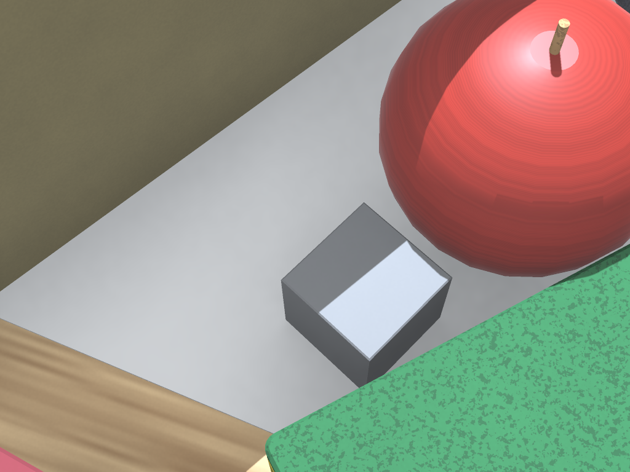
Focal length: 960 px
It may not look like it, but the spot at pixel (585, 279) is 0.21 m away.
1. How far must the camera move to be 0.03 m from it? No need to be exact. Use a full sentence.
That would be 0.18 m.
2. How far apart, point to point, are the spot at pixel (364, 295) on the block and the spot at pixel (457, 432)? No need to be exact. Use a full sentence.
Between the spot at pixel (364, 295) on the block and the spot at pixel (457, 432), the distance is 0.04 m.
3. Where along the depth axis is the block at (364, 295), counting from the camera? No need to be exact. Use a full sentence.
In camera coordinates, the block at (364, 295) has a depth of 0.22 m.
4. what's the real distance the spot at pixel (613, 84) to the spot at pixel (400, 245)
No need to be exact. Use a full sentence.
The 3D distance between the spot at pixel (613, 84) and the spot at pixel (400, 245) comes to 0.06 m.
